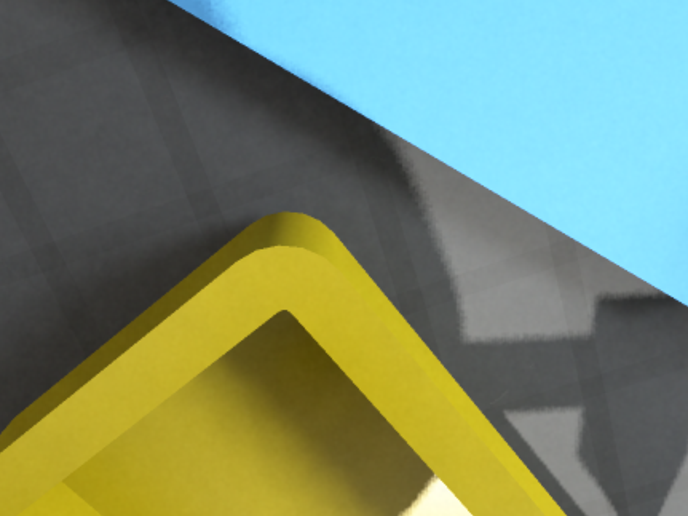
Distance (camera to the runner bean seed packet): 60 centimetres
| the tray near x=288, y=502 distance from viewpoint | 10 centimetres |
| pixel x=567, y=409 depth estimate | 10 centimetres |
